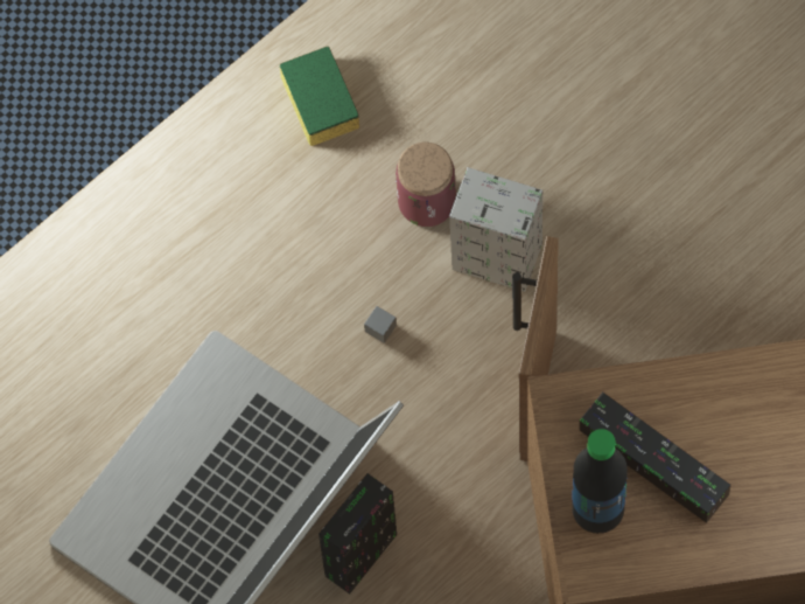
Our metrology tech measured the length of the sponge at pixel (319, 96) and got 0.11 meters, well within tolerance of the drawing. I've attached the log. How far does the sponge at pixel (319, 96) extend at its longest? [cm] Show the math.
Real size = 11.0 cm (given)
So the length is 11.0 cm.
